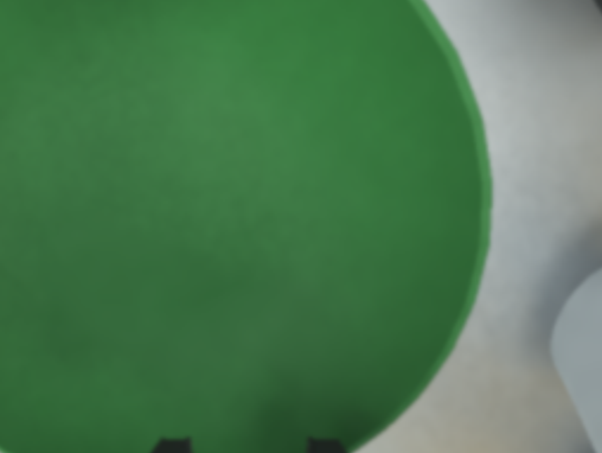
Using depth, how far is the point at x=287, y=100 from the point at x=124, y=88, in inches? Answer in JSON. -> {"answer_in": 2}
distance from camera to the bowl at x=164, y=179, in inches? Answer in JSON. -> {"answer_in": 5}
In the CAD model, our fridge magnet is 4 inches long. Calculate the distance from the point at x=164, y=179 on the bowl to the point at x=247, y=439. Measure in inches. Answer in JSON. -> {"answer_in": 4}
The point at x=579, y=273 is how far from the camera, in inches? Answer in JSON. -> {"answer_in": 7}
